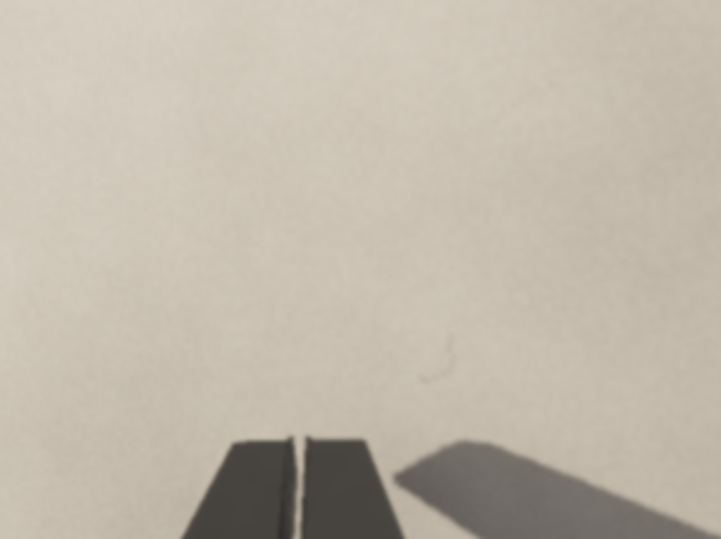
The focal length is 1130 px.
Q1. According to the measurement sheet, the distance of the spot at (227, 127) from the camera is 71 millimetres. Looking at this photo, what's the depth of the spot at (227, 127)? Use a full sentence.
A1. The distance between the lens and the spot at (227, 127) is 71 millimetres.

